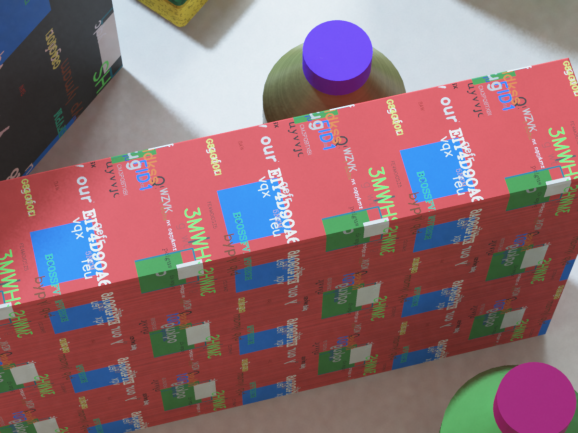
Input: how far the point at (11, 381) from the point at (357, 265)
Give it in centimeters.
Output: 15.3
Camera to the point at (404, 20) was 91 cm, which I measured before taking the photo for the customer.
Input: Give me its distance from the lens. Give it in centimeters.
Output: 91
